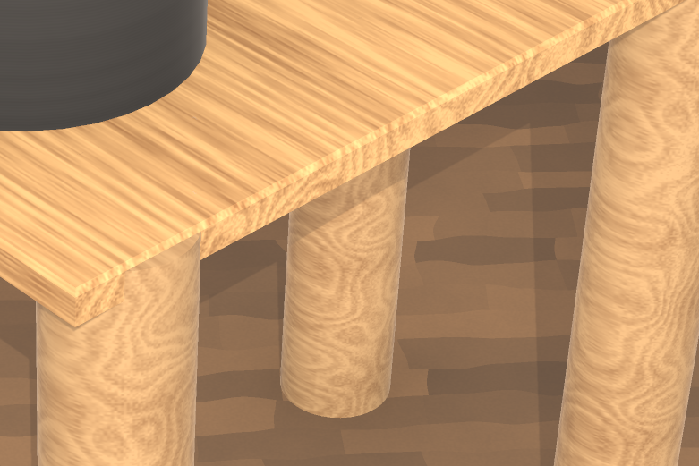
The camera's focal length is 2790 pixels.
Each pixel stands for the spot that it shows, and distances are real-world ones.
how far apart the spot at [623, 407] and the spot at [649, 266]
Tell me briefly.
Around 39 millimetres.
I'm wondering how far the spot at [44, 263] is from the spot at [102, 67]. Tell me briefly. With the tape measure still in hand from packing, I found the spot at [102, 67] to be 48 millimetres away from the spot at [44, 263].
The stated value is 48 millimetres.
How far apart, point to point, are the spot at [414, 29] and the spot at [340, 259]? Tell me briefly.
I get 163 millimetres.
